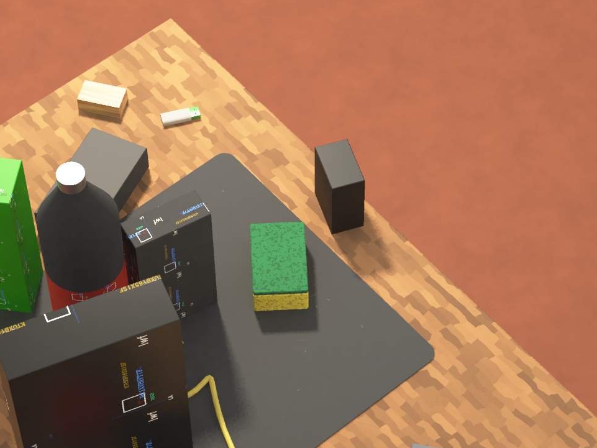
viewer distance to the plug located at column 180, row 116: 2.6 m
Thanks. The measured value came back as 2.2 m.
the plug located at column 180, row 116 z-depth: 2.2 m
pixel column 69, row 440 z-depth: 1.8 m
